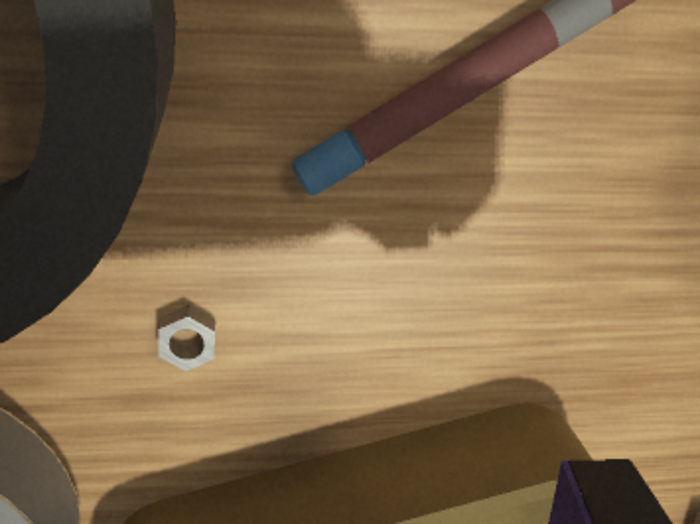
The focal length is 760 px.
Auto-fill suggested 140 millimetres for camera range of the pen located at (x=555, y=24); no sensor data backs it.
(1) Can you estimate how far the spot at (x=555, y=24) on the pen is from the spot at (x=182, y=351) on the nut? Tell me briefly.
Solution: approx 110 millimetres
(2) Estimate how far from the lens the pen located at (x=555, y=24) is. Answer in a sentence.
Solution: That's 161 millimetres.
